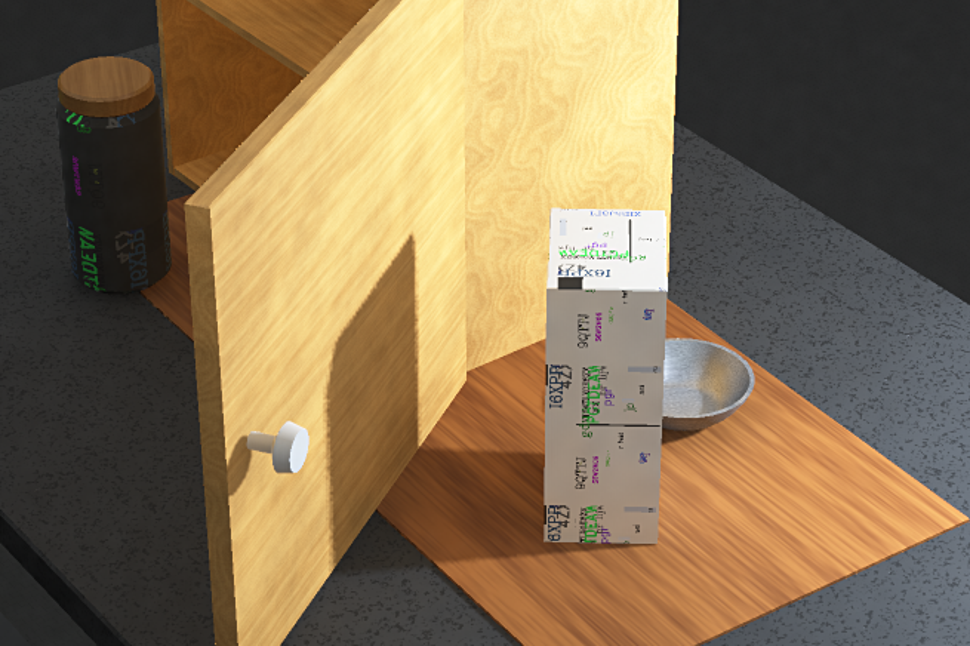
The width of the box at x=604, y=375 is 0.07 m.
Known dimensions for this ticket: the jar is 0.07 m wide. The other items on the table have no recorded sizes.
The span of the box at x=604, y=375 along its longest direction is 0.21 m.
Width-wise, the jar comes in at 0.07 m.
